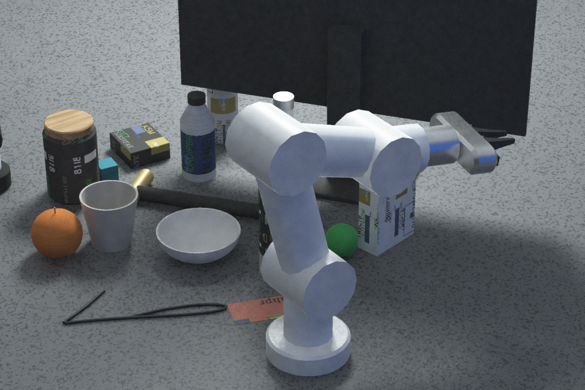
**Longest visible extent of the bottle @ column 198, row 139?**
Approx. 16cm

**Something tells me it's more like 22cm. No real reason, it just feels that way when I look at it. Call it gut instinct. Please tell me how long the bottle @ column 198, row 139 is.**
Approx. 16cm

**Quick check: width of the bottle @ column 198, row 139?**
Approx. 6cm

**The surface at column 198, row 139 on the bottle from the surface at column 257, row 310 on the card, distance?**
Approx. 39cm

